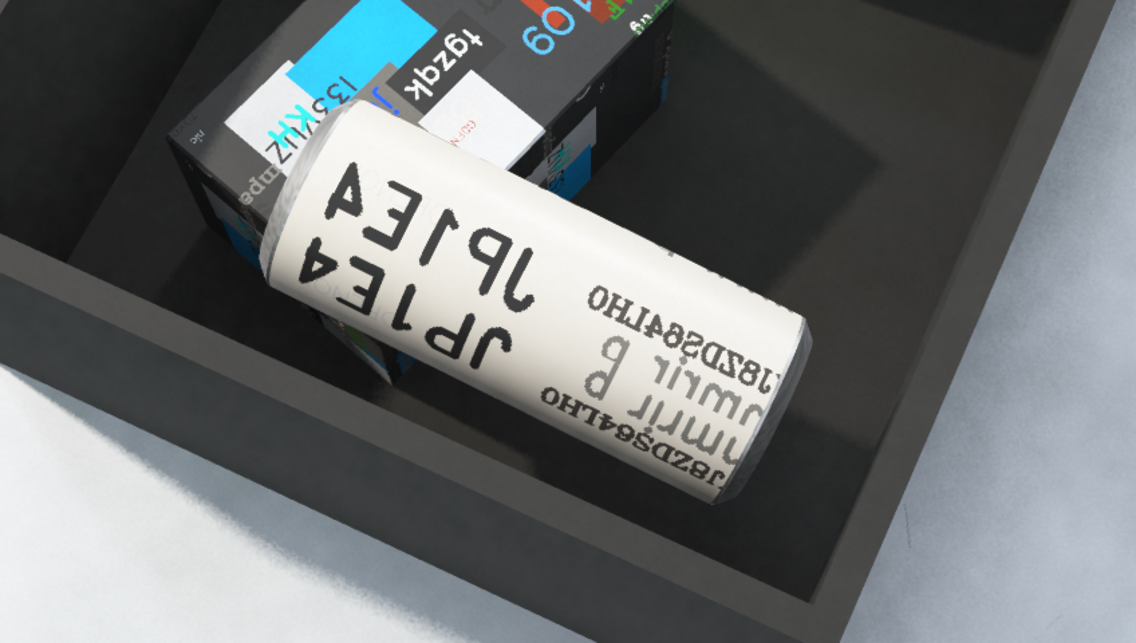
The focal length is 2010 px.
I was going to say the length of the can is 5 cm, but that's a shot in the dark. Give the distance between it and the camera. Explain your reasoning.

Actual span ≈ 13.3 cm
Edge pixels: (287, 179), (778, 421)
Span in the image = √((778 - 287)² + (421 - 179)²) = 547 px
Distance = focal length · actual span / span in the image = 2010 · 13.3 / 547 = 48.9 cm
